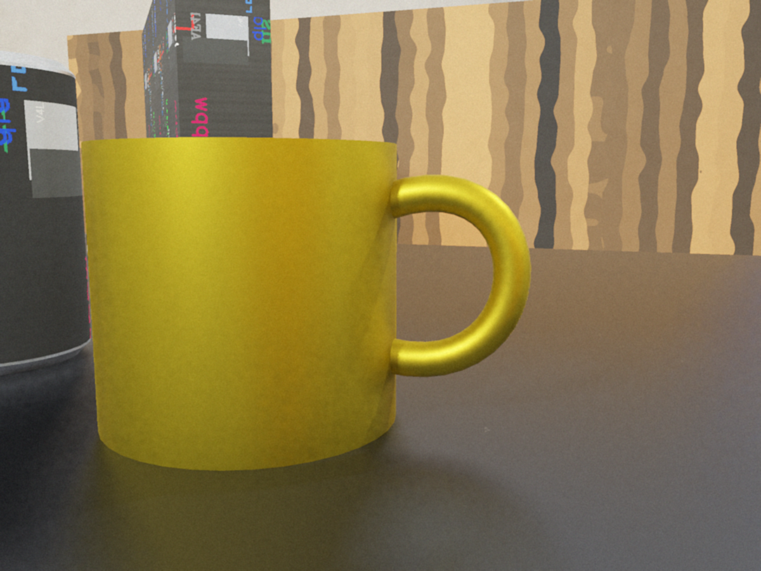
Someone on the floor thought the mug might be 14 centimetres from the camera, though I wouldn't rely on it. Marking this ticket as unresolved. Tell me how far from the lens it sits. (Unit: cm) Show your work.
Physical span ≈ 7.7 cm
Endpoints: (304, 138), (312, 460)
Span in pixels = √((312 - 304)² + (460 - 138)²) = 322 px
Focal length ≈ 750 px
Depth = focal length × physical span / span in pixels = 750 × 7.7 / 322 = 17.9 cm
